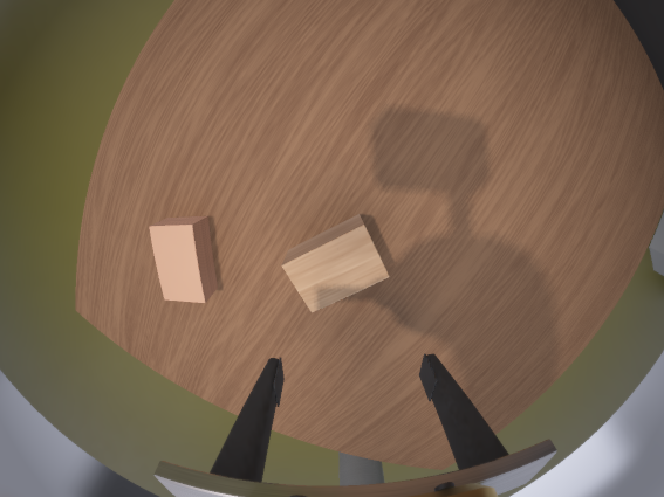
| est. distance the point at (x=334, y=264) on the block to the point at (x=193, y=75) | 18 cm |
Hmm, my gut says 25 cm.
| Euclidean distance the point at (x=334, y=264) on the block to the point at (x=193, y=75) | 18 cm |
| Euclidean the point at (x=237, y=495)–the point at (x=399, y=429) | 31 cm |
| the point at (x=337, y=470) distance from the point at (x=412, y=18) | 205 cm |
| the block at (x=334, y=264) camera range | 17 cm |
